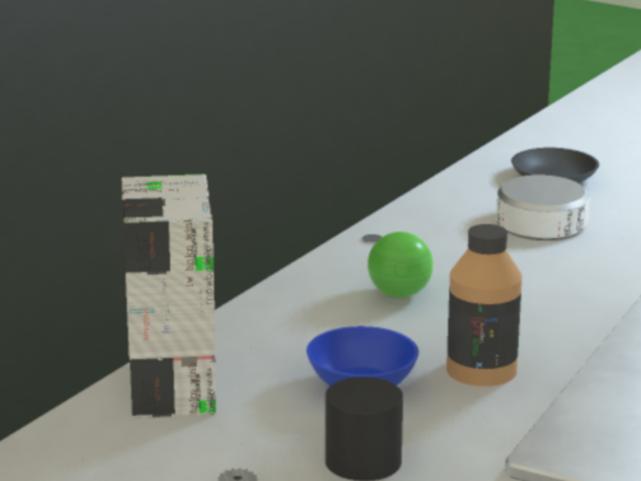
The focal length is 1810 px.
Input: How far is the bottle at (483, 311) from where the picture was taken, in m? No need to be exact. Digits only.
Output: 1.4
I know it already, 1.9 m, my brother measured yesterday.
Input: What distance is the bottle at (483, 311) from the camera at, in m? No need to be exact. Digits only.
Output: 1.9
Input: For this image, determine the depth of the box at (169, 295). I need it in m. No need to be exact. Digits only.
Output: 1.8
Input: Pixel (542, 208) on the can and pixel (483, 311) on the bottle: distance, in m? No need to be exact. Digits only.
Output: 0.4
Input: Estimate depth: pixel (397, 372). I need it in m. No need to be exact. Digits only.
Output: 1.9
